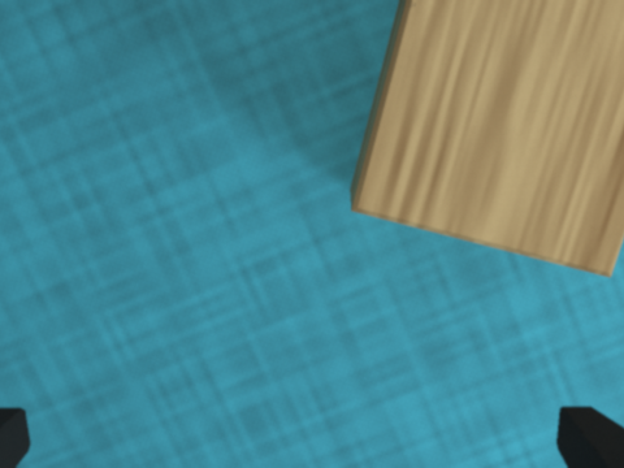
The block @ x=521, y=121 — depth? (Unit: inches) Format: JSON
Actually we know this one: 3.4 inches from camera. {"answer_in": 3.4}
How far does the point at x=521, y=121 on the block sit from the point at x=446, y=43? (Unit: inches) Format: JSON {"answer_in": 0.6}
